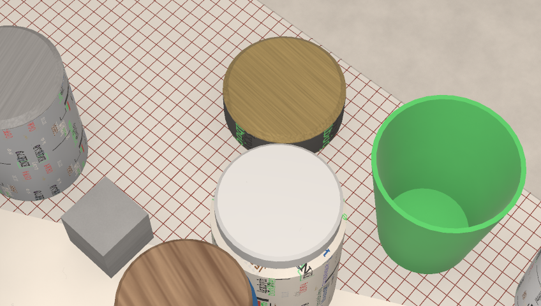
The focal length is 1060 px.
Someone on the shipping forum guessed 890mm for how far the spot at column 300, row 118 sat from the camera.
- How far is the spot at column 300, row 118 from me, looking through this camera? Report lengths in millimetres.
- about 712mm
